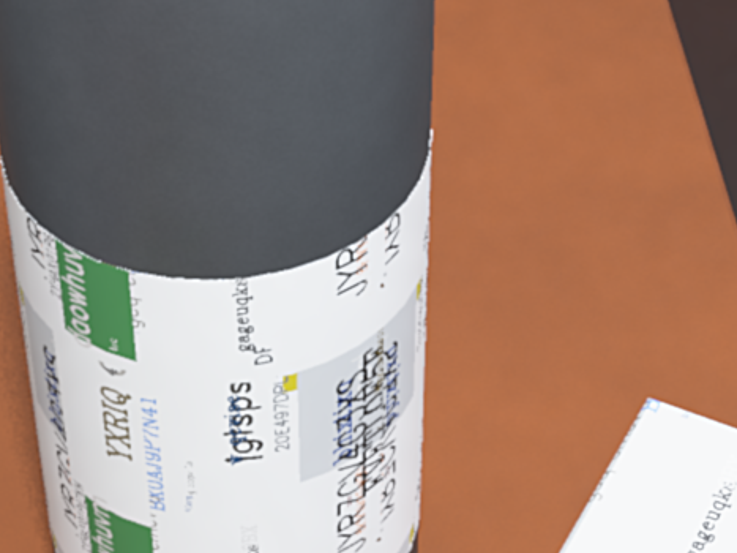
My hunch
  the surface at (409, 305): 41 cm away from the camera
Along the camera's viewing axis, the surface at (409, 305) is 48.3 cm out.
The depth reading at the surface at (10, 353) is 64.6 cm.
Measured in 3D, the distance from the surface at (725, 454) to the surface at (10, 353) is 35.9 cm.
